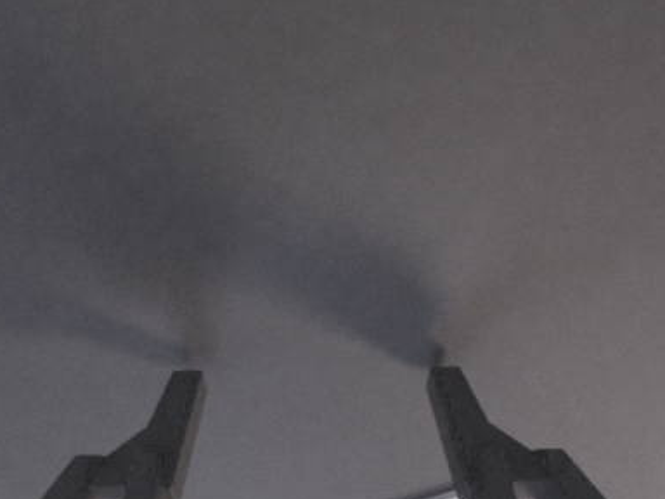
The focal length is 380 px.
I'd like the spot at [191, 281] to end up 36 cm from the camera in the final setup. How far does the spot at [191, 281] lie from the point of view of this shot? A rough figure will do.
around 10 cm
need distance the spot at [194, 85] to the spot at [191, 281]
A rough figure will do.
around 5 cm
